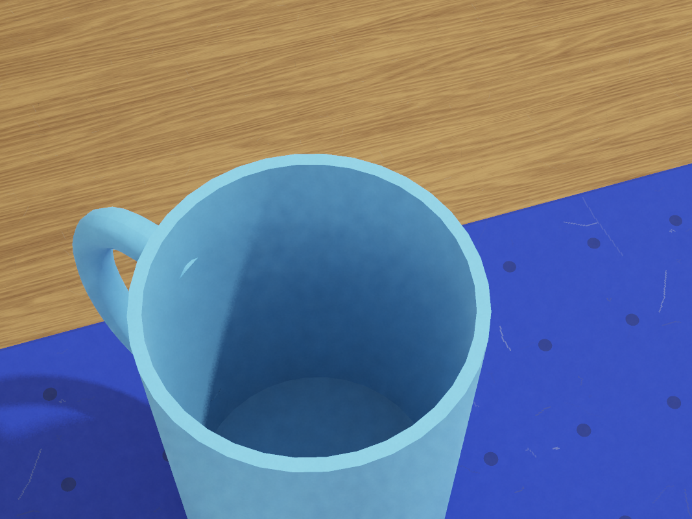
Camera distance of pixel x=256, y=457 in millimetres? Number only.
225
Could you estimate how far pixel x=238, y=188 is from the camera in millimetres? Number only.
262
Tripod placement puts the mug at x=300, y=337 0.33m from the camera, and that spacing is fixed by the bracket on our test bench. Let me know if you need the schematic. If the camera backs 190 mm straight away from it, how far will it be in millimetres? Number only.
520
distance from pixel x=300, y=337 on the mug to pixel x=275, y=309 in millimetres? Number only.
20
